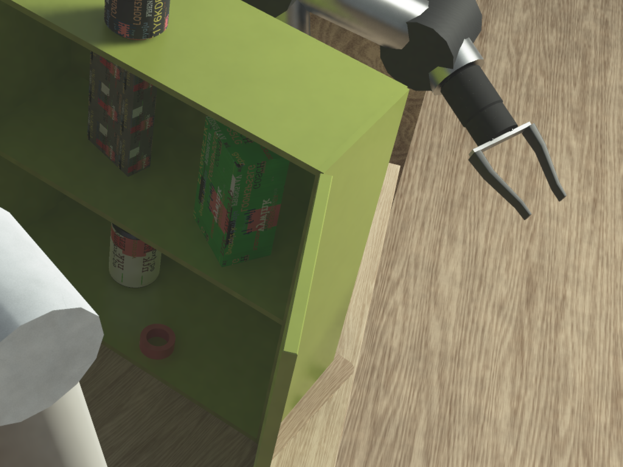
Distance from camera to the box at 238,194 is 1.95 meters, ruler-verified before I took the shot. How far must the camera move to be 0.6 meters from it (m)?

1.35 meters

